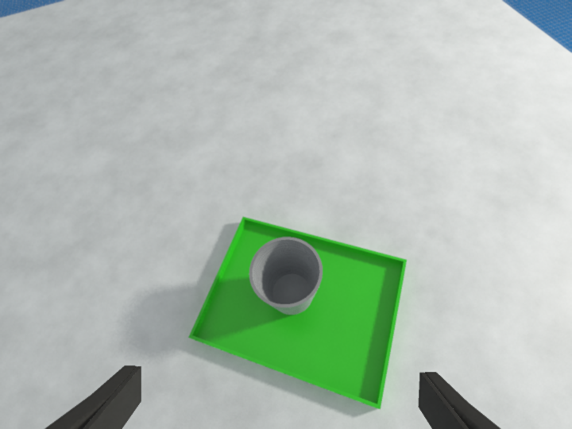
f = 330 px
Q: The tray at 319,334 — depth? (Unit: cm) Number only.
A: 37.8
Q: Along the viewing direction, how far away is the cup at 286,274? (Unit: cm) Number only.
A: 41.3
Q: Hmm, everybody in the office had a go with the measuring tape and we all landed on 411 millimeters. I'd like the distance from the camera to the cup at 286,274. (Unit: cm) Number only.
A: 41.1
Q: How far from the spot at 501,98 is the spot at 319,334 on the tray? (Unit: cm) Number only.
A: 47.7
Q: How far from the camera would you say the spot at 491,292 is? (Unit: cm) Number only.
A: 38.5
